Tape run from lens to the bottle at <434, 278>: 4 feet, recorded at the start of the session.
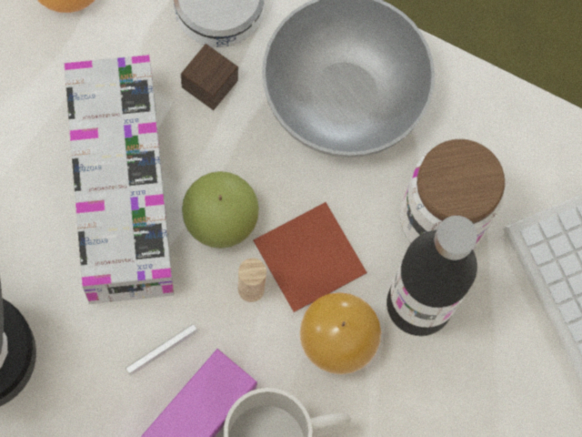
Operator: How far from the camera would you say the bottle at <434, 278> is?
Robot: 4 feet.
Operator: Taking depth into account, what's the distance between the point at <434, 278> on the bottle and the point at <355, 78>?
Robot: About 0.9 feet.
